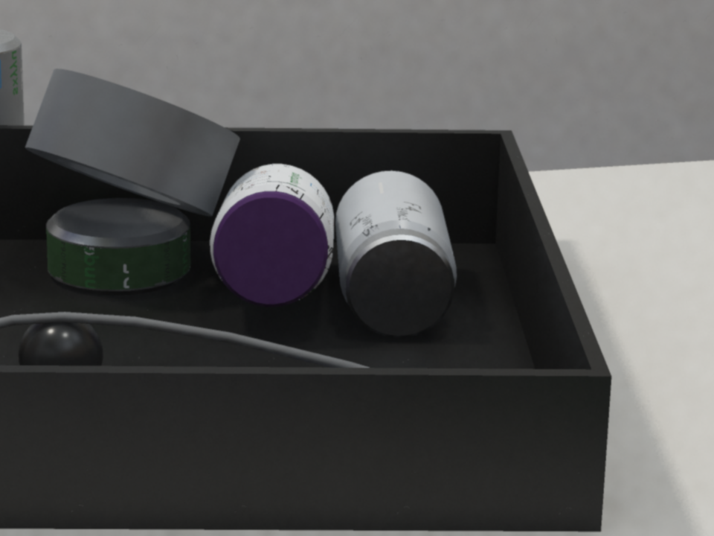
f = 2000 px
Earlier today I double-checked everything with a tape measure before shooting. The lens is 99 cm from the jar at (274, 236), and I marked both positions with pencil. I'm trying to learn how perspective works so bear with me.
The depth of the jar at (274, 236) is 99 cm.
